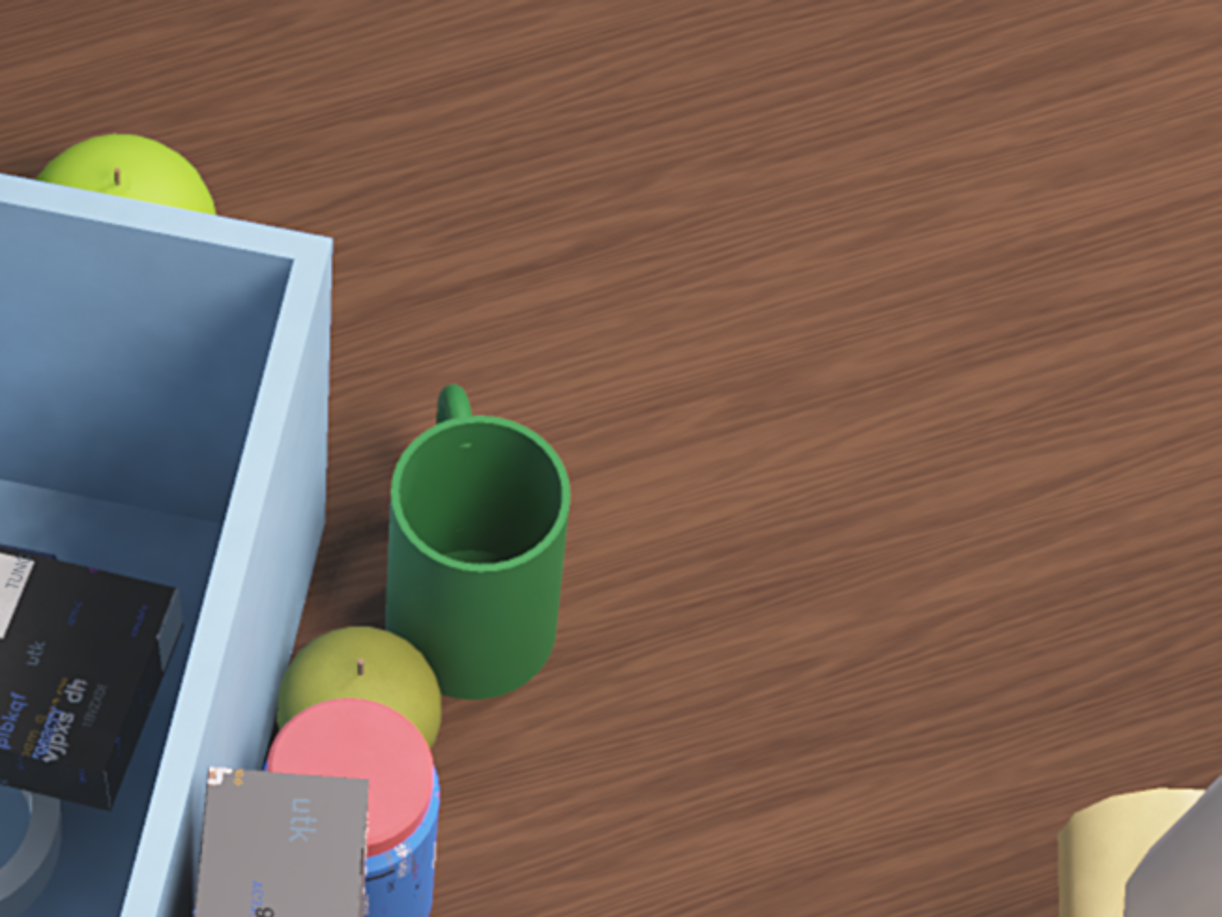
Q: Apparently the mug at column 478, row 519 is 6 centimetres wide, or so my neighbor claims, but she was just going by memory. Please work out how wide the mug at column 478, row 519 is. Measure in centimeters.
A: 7 cm
